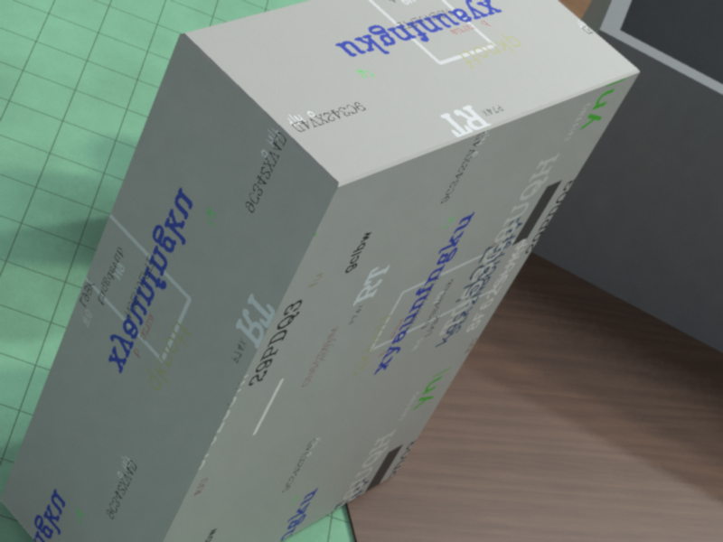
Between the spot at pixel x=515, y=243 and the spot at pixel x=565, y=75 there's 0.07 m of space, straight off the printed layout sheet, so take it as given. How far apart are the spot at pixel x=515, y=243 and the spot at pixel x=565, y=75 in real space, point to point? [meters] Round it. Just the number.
0.07
